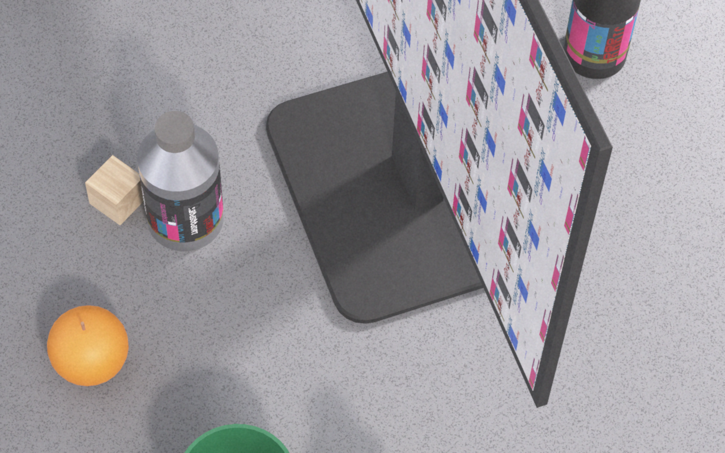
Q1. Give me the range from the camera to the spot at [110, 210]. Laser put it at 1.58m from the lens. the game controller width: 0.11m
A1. 1.58m

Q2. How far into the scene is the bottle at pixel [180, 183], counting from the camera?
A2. 1.49m

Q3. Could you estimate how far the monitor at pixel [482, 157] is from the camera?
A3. 1.29m

